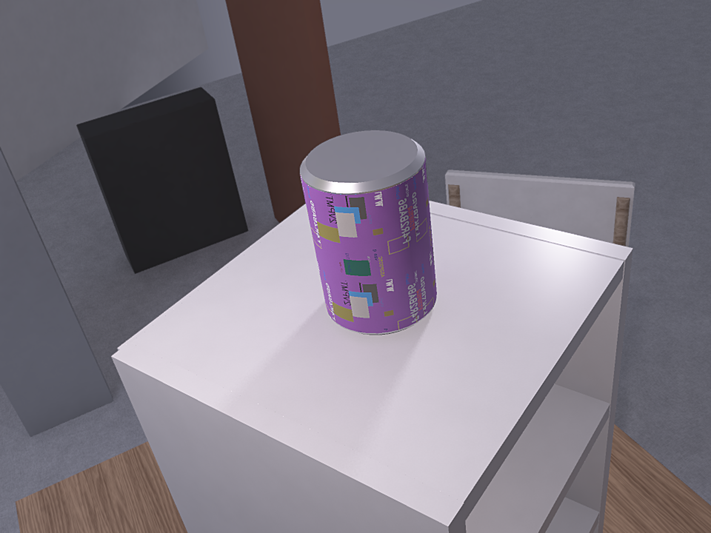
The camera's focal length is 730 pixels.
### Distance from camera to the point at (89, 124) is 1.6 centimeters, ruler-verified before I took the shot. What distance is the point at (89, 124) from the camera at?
I think there's been a mix-up: it looks like 284.7 centimeters, not 1.6 centimeters.

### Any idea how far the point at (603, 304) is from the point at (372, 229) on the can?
17.2 centimeters

